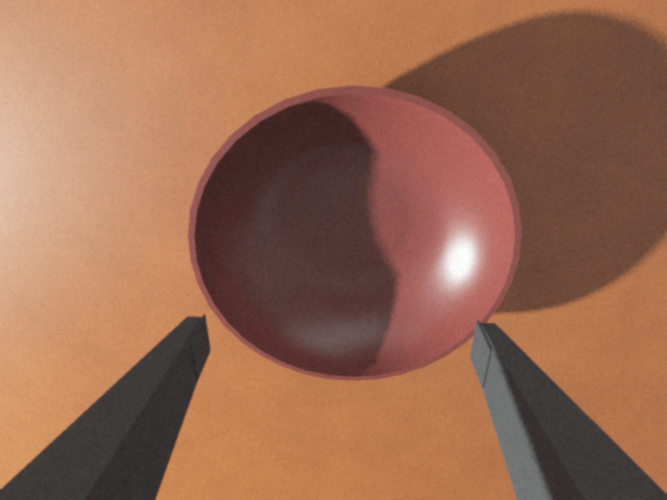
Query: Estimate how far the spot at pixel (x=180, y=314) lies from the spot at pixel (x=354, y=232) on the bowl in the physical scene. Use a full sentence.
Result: The direct distance between the spot at pixel (x=354, y=232) on the bowl and the spot at pixel (x=180, y=314) works out to 123 millimetres.
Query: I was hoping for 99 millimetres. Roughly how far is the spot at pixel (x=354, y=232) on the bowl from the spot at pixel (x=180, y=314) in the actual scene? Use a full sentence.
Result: Between the spot at pixel (x=354, y=232) on the bowl and the spot at pixel (x=180, y=314), the distance is 123 millimetres.
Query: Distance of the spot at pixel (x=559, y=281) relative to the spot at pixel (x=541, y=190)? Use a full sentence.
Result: In the real scene, the spot at pixel (x=541, y=190) and the spot at pixel (x=559, y=281) are separated by 61 millimetres, point to point.
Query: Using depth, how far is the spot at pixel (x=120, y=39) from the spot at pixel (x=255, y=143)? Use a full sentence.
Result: As the crow flies, the spot at pixel (x=120, y=39) to the spot at pixel (x=255, y=143) is 80 millimetres.
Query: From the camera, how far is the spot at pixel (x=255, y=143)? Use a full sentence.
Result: The spot at pixel (x=255, y=143) sits 197 millimetres from the camera.
